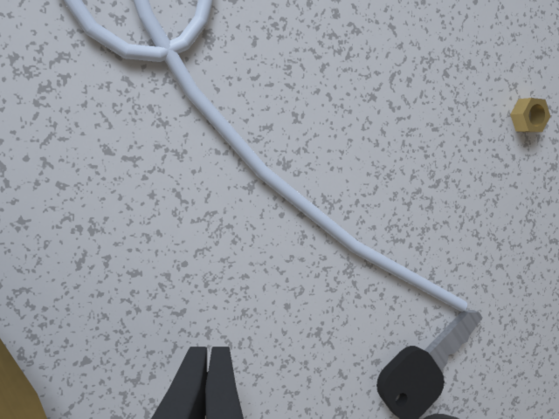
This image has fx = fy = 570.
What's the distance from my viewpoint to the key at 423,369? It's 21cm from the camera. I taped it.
21cm
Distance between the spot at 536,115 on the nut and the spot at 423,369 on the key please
10.6cm
